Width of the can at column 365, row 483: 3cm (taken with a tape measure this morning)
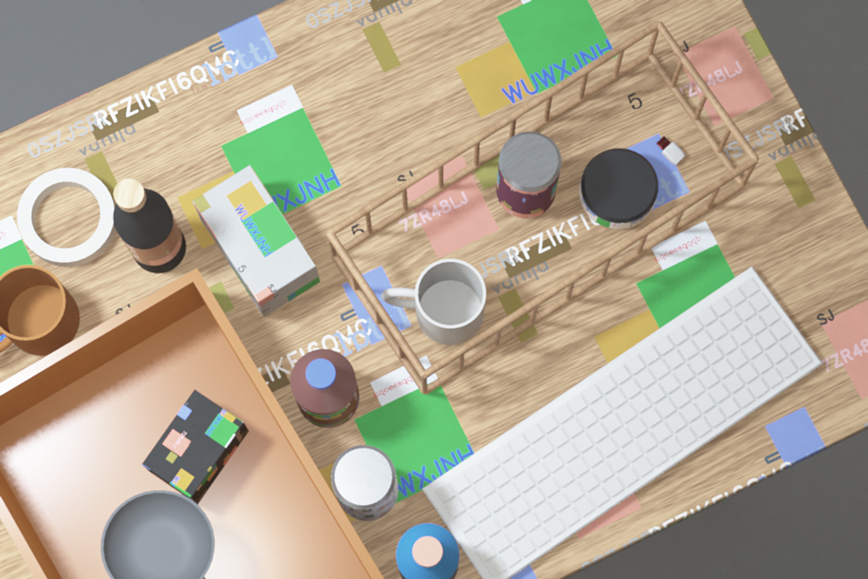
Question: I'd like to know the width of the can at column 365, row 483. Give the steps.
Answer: Real span = 3.0 cm (given)
There's nothing to calculate: the width is 3.0 cm.
